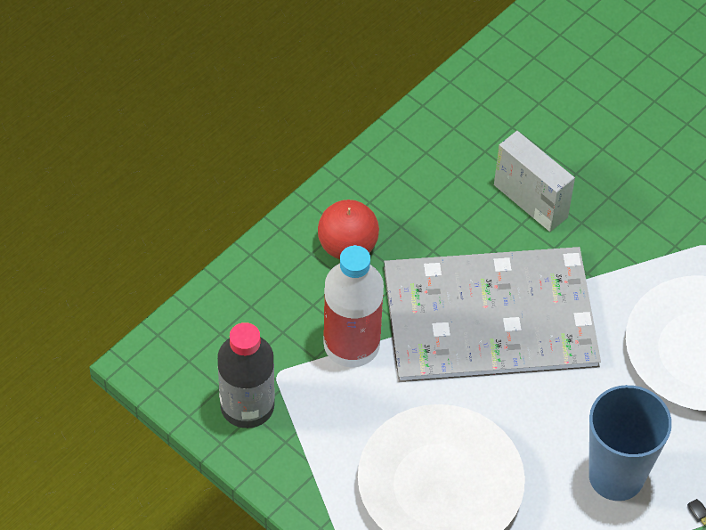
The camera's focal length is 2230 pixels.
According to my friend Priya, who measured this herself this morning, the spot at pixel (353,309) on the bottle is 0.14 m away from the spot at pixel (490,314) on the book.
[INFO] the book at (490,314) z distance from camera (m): 1.74
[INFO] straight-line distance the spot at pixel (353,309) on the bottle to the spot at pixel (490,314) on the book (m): 0.14
